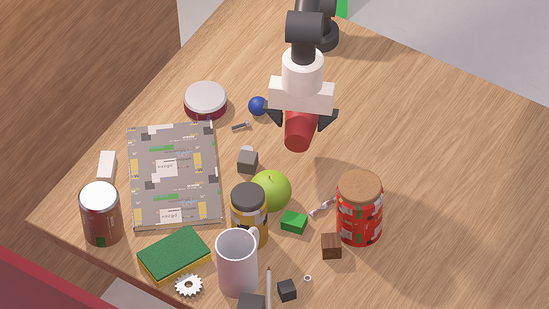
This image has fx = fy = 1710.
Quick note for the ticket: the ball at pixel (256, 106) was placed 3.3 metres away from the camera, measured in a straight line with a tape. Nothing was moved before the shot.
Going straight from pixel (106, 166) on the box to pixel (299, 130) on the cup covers 0.4 metres.
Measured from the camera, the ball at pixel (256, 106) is 3.3 metres away.
